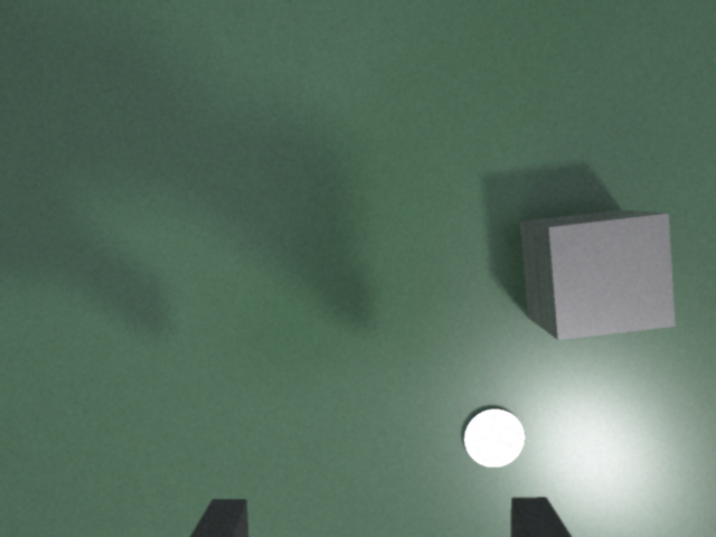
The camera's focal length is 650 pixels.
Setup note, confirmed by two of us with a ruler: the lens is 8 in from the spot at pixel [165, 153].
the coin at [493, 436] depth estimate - 8 in
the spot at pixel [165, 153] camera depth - 8 in
